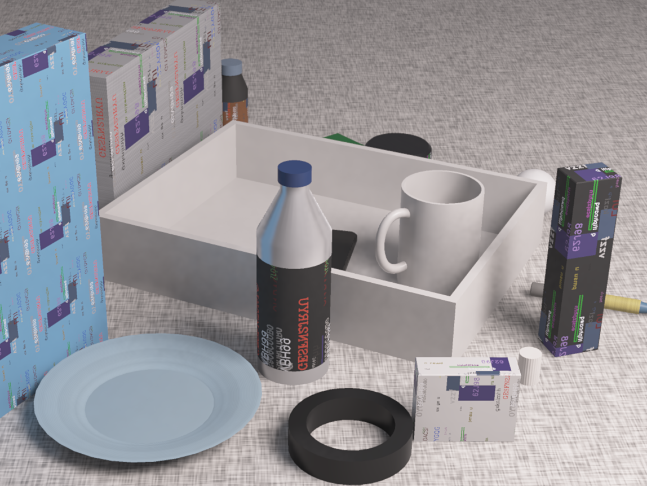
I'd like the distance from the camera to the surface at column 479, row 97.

182cm.

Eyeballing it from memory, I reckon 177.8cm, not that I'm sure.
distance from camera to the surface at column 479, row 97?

182cm.

